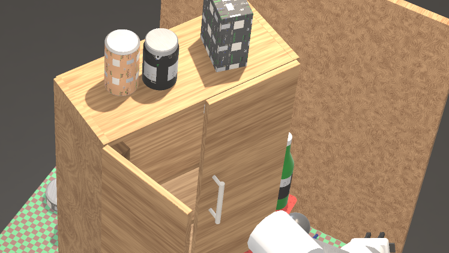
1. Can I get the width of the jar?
It measures about 0.07 m.
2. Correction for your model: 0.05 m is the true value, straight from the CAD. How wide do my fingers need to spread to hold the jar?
I'll go with the given 0.05 m.
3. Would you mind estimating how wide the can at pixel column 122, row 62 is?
0.05 m
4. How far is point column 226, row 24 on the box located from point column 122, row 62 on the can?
Straight line: 0.16 m.
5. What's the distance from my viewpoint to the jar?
1.97 m from the camera.
